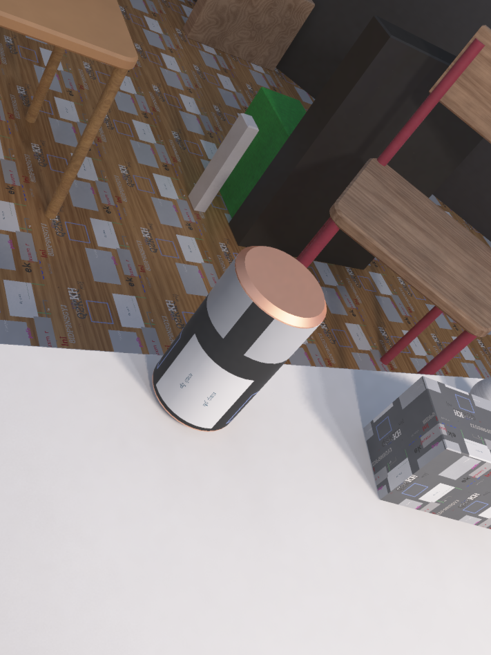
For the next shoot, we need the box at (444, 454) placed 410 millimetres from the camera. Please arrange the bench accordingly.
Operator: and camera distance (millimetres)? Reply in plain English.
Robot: 498 millimetres, roughly.
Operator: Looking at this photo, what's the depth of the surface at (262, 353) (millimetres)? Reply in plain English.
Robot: Roughly 429 millimetres.
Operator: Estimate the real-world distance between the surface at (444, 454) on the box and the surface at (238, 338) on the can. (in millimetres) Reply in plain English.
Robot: Straight line: 181 millimetres.
